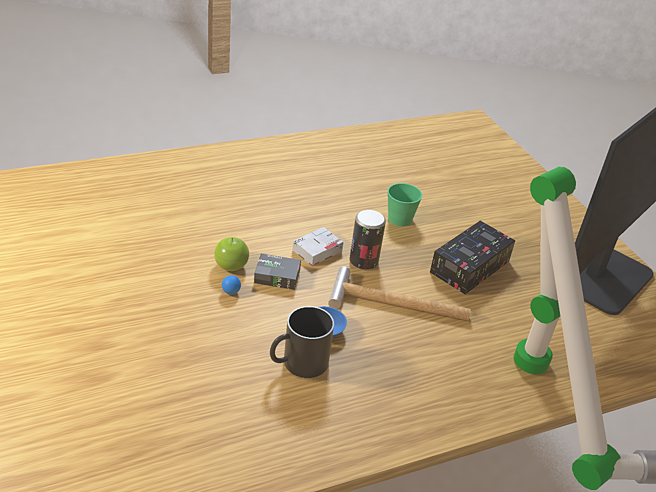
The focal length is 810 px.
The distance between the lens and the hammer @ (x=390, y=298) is 1.68 m.
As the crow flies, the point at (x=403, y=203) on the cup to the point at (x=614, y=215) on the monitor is 0.47 m.
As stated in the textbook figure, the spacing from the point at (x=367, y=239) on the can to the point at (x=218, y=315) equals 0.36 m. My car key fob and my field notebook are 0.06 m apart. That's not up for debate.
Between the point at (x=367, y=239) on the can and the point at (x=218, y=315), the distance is 0.36 m.
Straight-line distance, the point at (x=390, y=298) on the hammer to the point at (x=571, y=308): 0.44 m.
